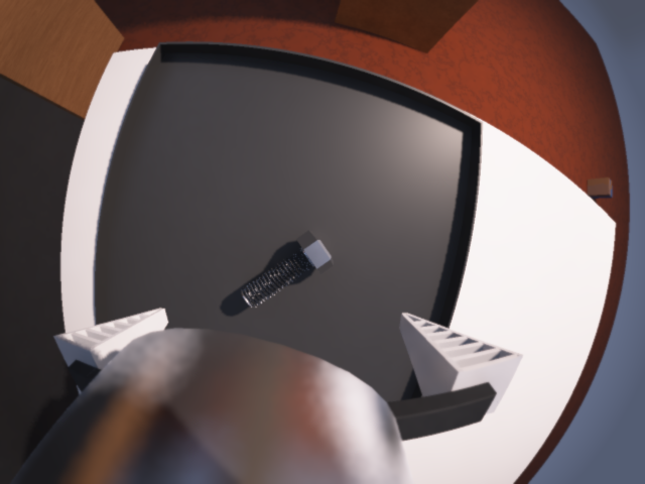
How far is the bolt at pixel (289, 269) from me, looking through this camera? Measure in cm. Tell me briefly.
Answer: It's 16.1 cm away.
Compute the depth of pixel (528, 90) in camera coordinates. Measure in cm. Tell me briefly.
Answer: The camera is 119 cm from pixel (528, 90).
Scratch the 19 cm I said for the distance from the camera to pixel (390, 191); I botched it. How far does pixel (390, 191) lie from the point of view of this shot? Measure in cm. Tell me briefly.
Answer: Somewhere near 18.6 cm.
